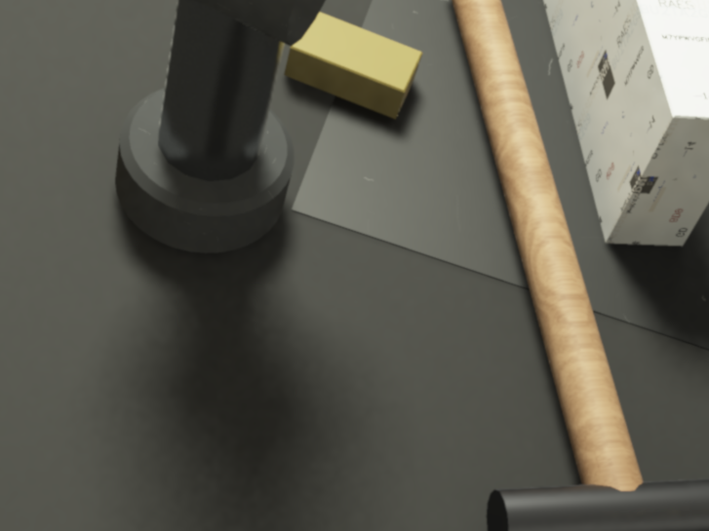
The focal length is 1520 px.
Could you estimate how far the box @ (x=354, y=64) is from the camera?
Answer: 752 mm
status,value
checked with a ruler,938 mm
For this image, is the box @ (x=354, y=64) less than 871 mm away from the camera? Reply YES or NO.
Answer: NO
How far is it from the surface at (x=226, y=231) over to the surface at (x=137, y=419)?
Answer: 120 mm
